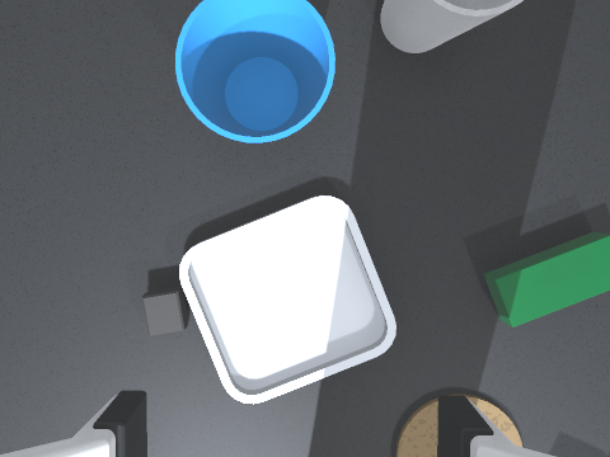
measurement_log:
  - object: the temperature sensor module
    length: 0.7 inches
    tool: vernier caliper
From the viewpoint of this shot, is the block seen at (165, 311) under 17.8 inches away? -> Yes
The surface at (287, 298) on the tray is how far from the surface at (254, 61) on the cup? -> 6.6 inches
